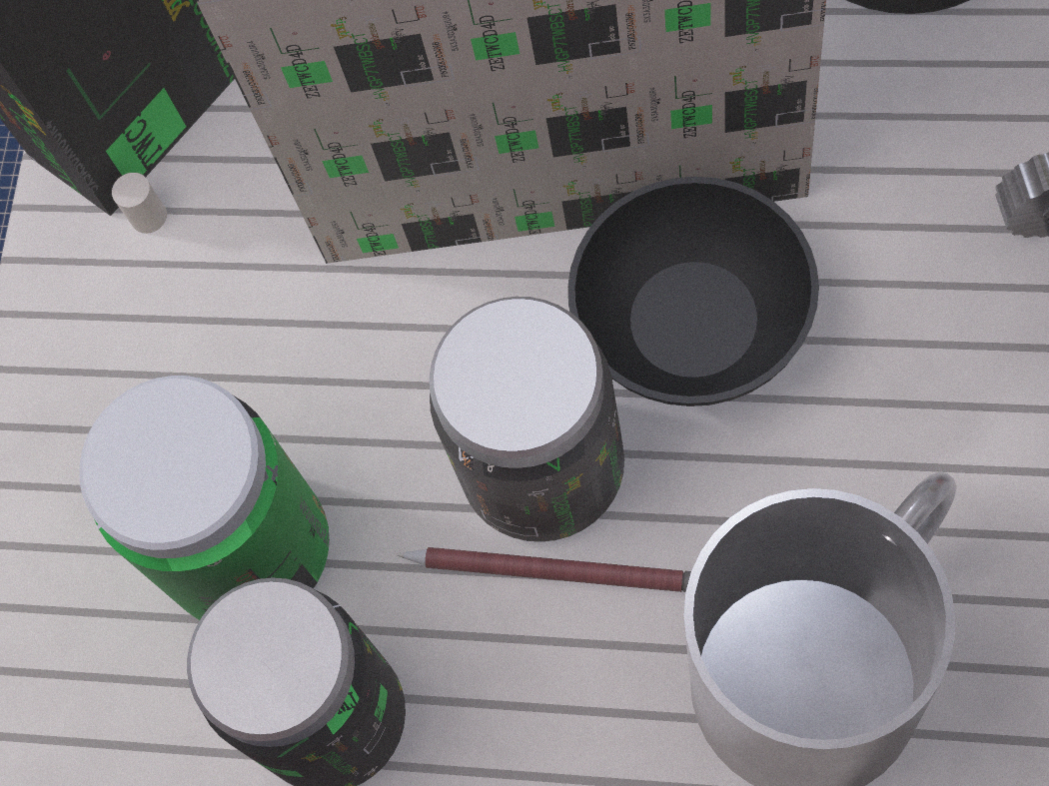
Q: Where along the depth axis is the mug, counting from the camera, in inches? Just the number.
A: 27
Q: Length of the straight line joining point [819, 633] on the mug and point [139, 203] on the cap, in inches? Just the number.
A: 14
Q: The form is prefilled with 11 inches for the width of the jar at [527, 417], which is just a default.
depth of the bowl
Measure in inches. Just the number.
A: 29
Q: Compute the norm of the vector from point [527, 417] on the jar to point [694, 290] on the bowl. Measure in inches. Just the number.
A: 6
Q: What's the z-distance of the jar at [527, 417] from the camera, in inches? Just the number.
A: 24
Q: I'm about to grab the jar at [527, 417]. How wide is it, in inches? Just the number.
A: 3
